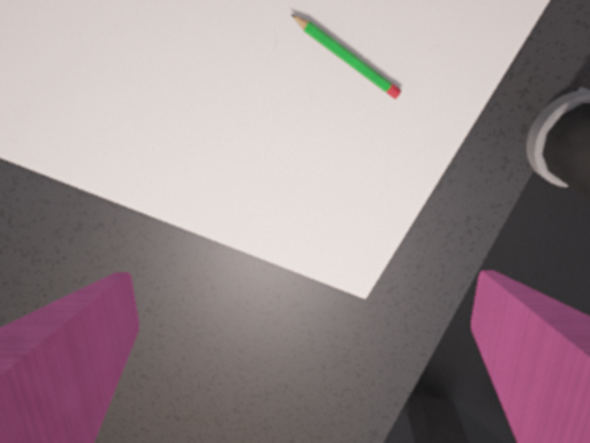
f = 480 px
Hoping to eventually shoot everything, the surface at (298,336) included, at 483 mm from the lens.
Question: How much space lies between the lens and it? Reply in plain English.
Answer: That's 575 mm.

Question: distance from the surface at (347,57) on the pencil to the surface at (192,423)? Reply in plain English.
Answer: roughly 502 mm

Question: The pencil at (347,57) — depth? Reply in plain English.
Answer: 433 mm from the camera.

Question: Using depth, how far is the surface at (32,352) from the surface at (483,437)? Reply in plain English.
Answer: roughly 1963 mm

